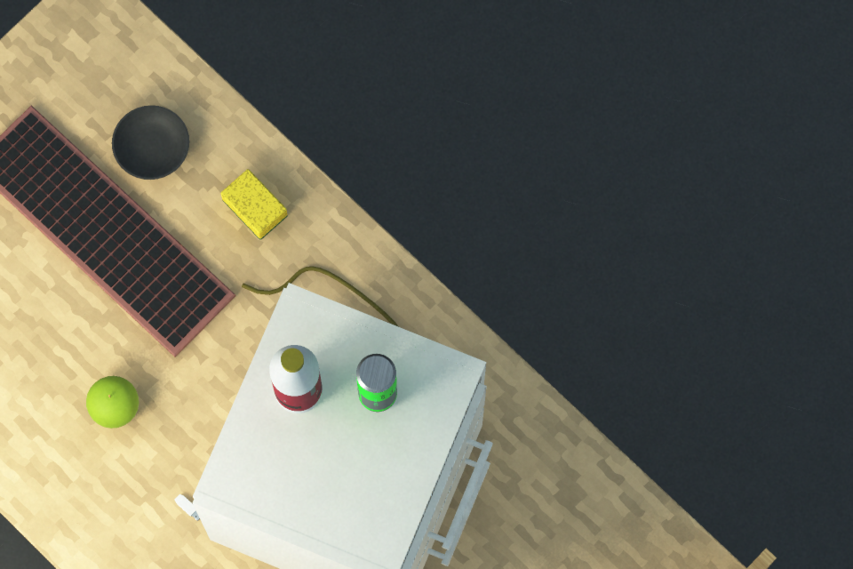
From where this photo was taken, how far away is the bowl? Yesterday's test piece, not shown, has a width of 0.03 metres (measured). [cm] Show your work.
Real span ≈ 11.6 cm
Edge pixels: (112, 142), (188, 142)
Span in the image = 188 - 112 = 76 px
Focal length ≈ 2730 px
Depth = focal length × real span / span in the image = 2730 × 11.6 / 76 = 416.7 cm
